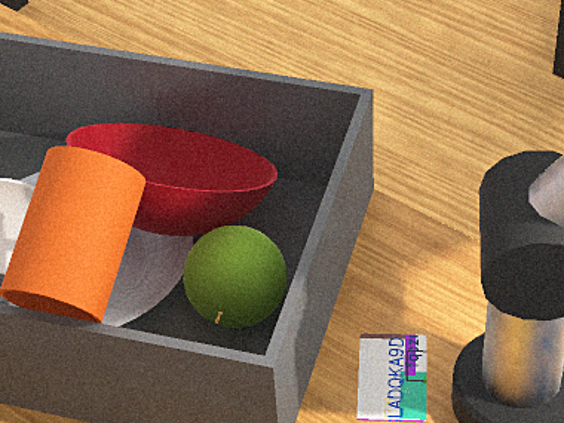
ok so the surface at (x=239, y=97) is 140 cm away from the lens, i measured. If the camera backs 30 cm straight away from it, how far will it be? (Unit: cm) 170 cm.
